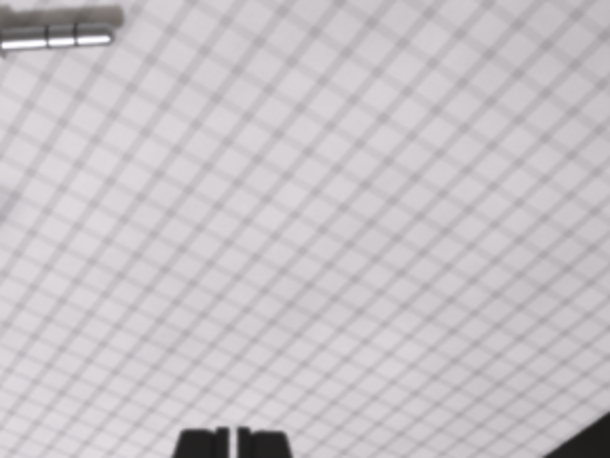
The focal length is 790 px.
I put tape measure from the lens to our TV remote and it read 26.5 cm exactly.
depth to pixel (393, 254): 25.9 cm
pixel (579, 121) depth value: 22.9 cm
